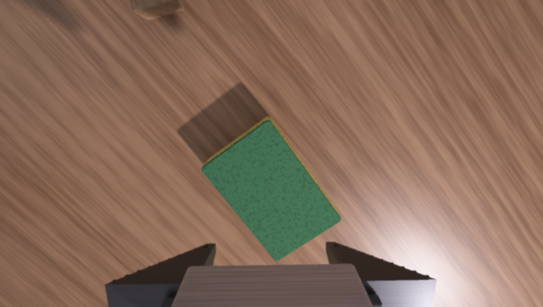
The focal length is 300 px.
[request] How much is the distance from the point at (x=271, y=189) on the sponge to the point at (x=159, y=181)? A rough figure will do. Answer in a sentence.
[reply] A straight line from the point at (x=271, y=189) on the sponge to the point at (x=159, y=181) would be 11 cm long.
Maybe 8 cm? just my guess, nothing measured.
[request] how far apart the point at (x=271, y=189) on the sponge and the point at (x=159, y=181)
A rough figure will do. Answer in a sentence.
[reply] Taking depth into account, the point at (x=271, y=189) on the sponge and the point at (x=159, y=181) are 11 cm apart.
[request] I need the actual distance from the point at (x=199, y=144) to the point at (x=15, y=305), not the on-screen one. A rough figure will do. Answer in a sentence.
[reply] Between the point at (x=199, y=144) and the point at (x=15, y=305), the distance is 28 cm.
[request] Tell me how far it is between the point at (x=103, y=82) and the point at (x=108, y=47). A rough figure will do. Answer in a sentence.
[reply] The direct distance between the point at (x=103, y=82) and the point at (x=108, y=47) works out to 3 cm.
